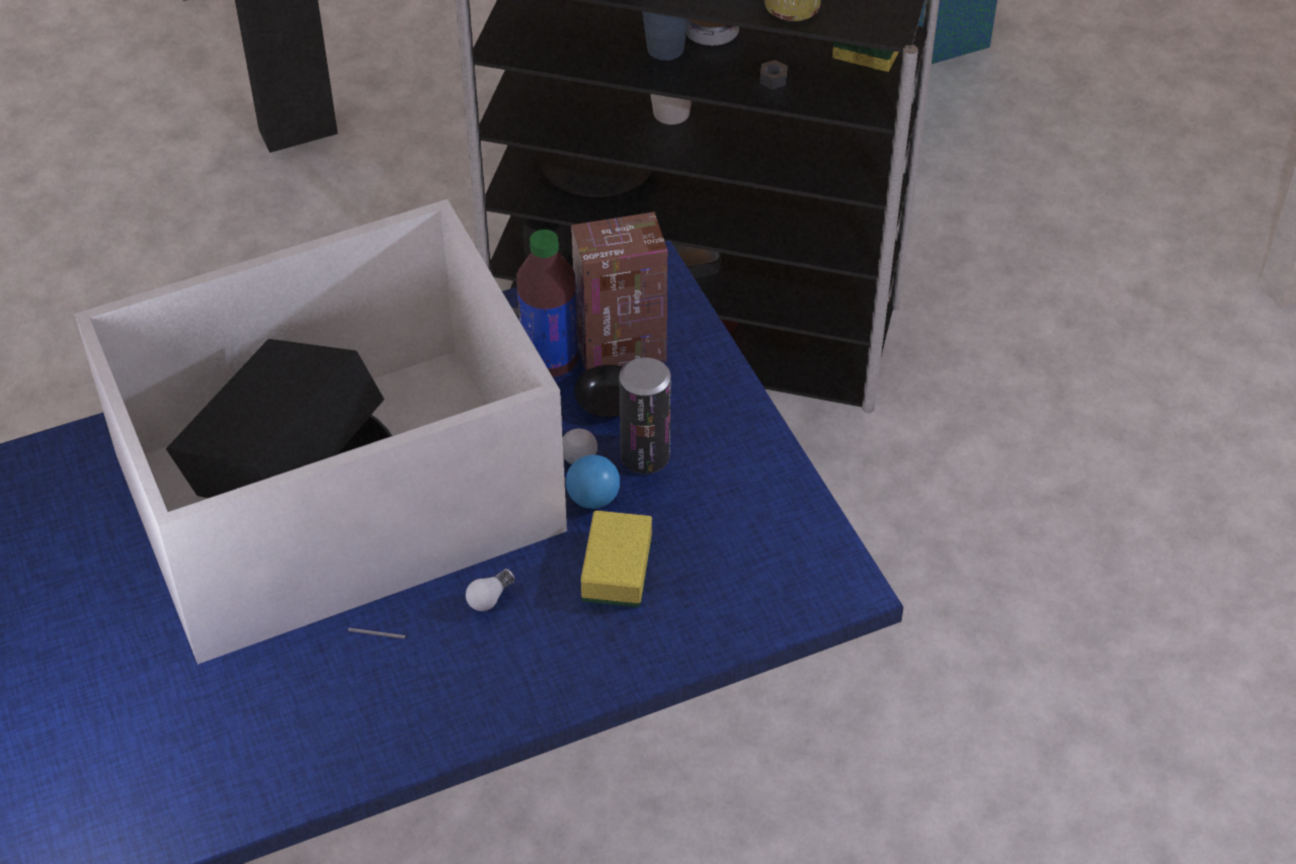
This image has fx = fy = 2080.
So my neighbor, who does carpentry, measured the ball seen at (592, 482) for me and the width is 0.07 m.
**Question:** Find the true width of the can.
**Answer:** 0.07 m.

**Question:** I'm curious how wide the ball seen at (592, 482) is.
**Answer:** 0.07 m.

